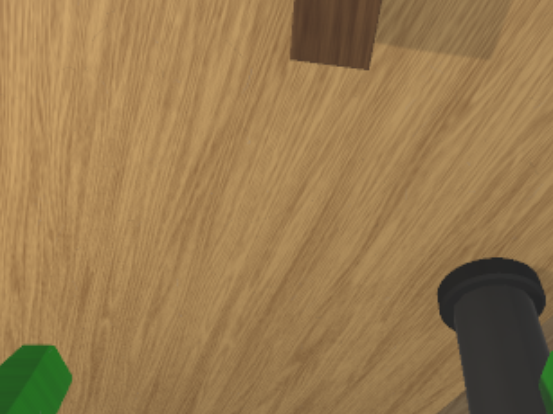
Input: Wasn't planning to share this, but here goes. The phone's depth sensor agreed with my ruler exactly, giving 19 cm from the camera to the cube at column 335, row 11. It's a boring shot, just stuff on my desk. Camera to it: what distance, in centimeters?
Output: 19
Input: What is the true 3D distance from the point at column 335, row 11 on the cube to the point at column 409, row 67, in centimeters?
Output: 6.1
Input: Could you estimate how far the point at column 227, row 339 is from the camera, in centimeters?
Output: 40.3
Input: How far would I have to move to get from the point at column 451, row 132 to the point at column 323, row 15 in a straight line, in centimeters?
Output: 10.2
